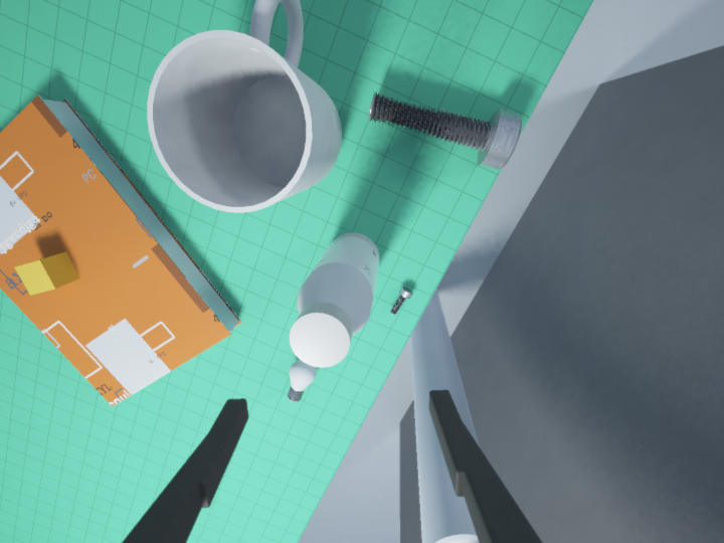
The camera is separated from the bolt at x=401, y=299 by 31.4 cm.
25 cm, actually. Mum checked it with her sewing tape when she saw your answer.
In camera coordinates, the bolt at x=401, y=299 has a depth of 25 cm.
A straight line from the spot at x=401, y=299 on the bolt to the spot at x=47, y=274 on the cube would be 22.5 cm long.
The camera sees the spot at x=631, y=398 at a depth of 39.8 cm.
